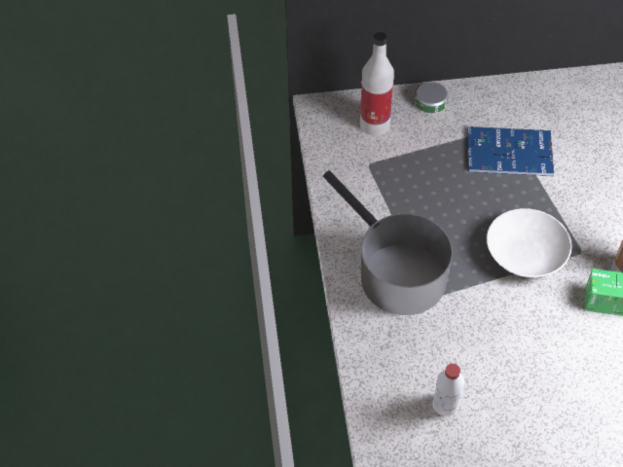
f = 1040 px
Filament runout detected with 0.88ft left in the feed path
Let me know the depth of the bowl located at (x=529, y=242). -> approximately 7.9ft
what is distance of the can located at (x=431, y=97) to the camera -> approximately 8.7ft
